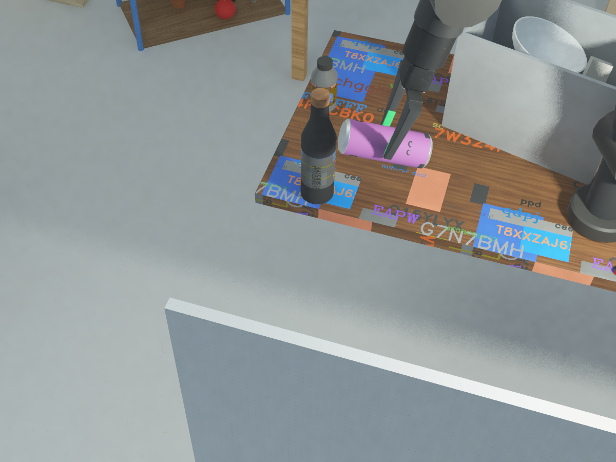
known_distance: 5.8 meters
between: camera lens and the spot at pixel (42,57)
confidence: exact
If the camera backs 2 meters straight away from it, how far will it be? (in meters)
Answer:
7.8 meters
